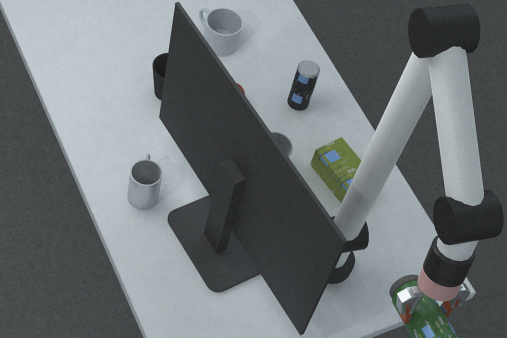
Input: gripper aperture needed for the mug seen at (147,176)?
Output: Measured across, the mug seen at (147,176) comes to 0.07 m.
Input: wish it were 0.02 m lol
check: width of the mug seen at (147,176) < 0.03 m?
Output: No
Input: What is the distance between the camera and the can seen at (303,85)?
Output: The range from the camera to the can seen at (303,85) is 2.33 m.
